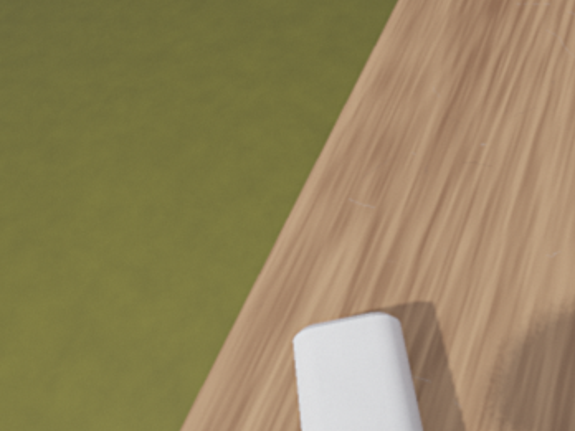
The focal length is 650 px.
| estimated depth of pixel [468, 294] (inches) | 8.1 |
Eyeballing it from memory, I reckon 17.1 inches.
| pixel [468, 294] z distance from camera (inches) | 8.1 |
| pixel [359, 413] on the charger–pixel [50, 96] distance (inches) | 62.6 |
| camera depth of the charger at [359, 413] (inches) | 6.8 |
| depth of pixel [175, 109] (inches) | 58.1 |
